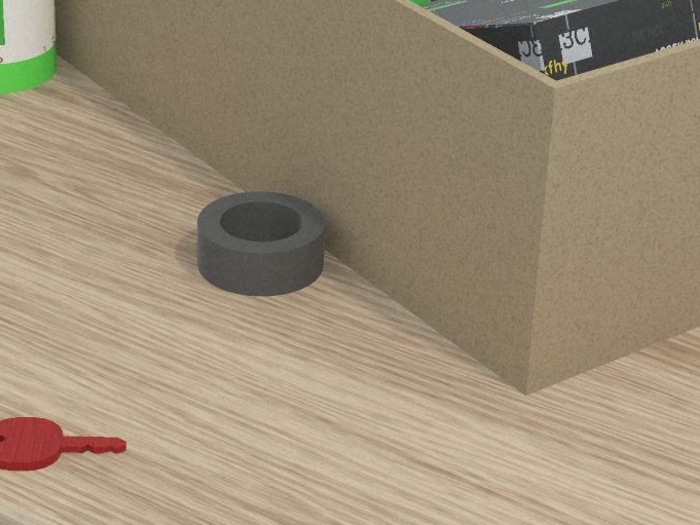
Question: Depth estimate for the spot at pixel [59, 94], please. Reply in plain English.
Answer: The spot at pixel [59, 94] has a depth from the camera of 90.3cm.

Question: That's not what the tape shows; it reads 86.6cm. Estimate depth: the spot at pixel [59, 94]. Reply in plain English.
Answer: Measured from the camera, the spot at pixel [59, 94] is 86.6cm away.

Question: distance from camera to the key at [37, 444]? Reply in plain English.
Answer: The z-distance from the camera to the key at [37, 444] is 63.4cm.

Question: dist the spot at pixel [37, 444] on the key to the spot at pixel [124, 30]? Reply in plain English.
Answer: The 3D distance between the spot at pixel [37, 444] on the key and the spot at pixel [124, 30] comes to 26cm.

